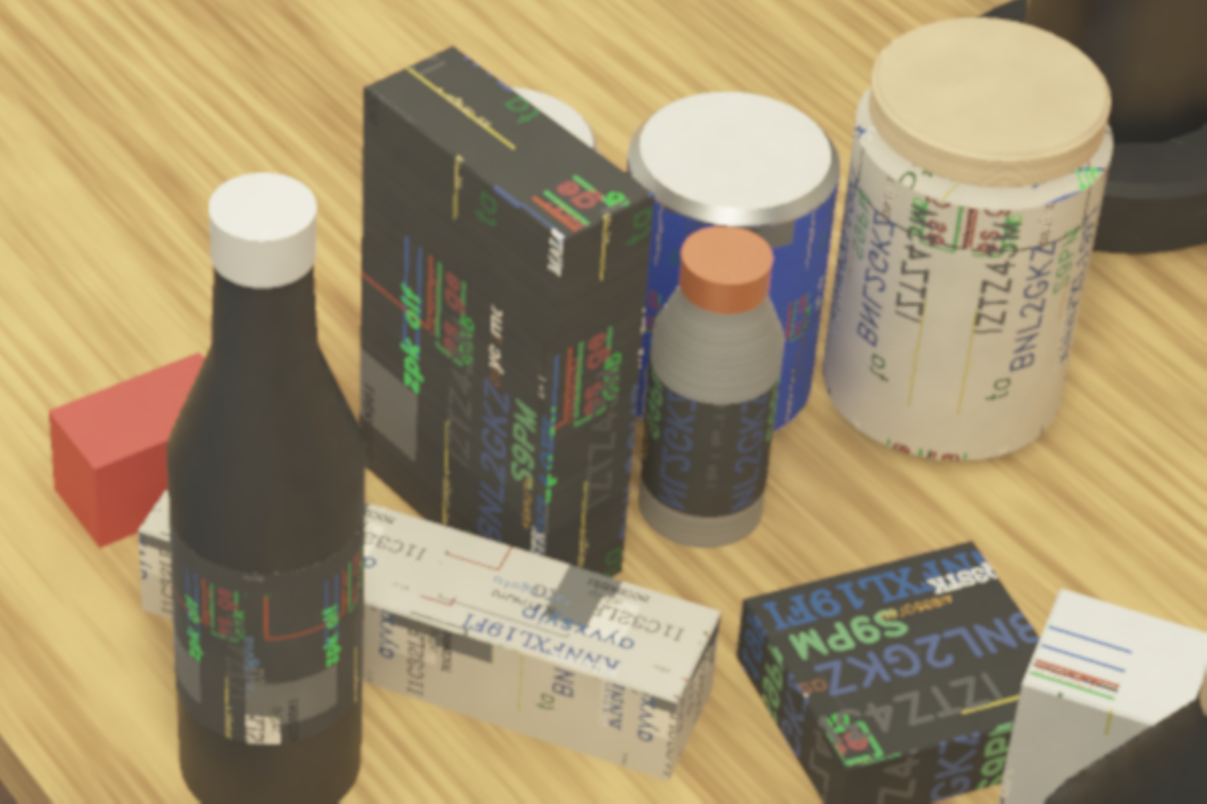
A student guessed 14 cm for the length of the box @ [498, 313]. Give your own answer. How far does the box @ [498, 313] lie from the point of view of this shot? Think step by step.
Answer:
Actual size: about 16.0 cm
Endpoints: (501, 543), (509, 87)
Apparent size = sqrt((509 - 501)^2 + (543 - 87)^2) = 456 px
Focal length: about 3250 px
Depth = focal length * actual size / apparent size = 3250 * 16.0 / 456 = 114.0 cm
